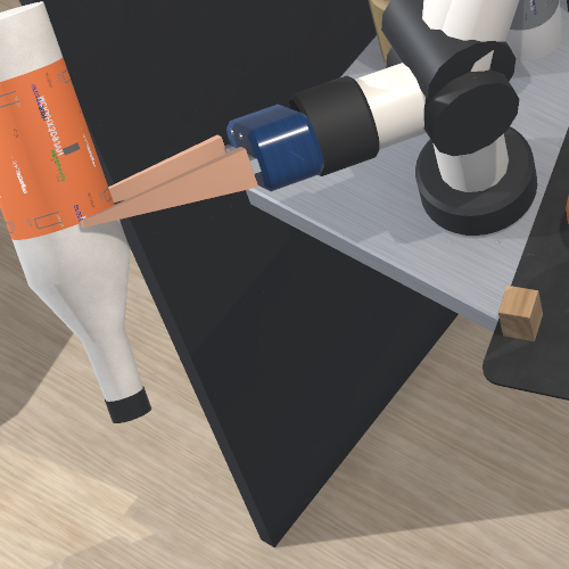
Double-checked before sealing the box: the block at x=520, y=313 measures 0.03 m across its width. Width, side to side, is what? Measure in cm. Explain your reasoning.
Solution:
Real span = 3.0 cm (given)
No estimate is needed, so the answer is 3.0 cm.
